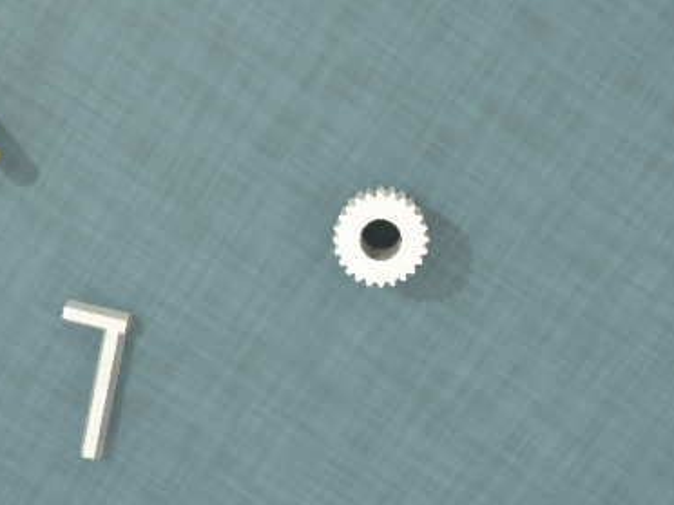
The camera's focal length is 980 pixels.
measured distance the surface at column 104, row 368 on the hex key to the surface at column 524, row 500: 15 centimeters
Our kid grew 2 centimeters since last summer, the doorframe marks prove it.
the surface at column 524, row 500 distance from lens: 33 centimeters
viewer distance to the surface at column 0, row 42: 31 centimeters
